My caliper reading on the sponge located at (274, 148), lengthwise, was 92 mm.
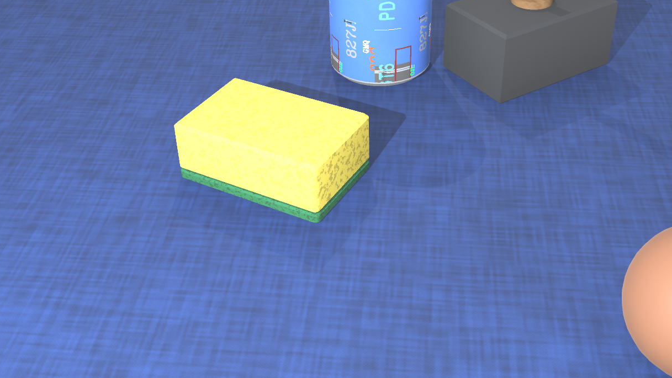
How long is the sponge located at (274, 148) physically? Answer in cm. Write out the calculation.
Physical size ≈ 9.2 cm, as given
Answer: 9.2 cm
